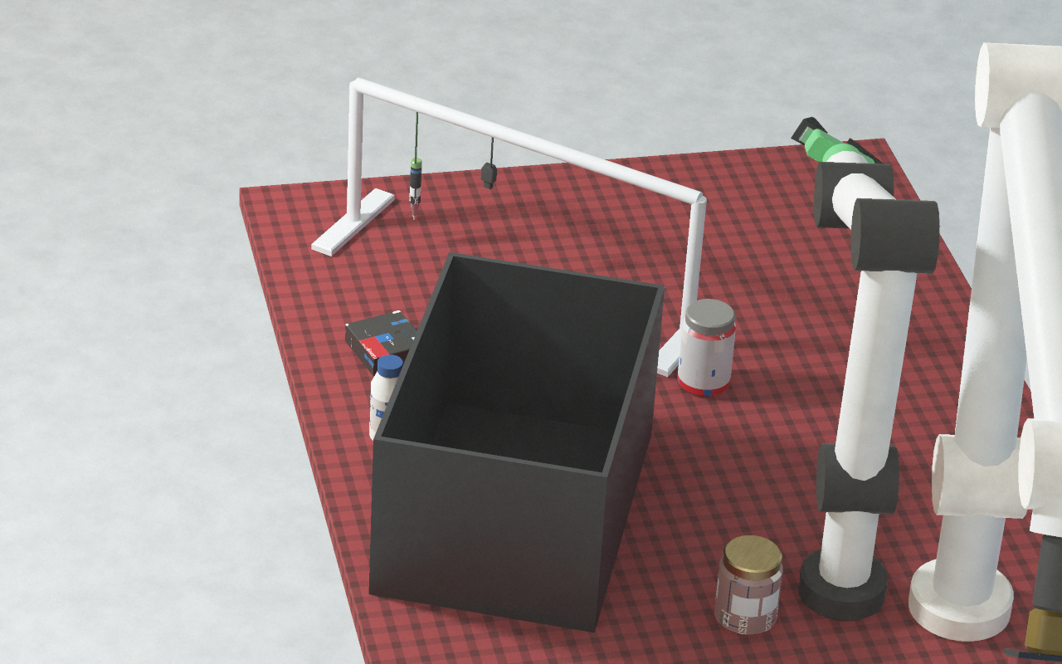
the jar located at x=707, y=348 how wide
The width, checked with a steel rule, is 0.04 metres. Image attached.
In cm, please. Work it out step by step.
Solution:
Actual span ≈ 4.0 cm (as stated)
There's nothing to calculate: the width is 4.0 cm.
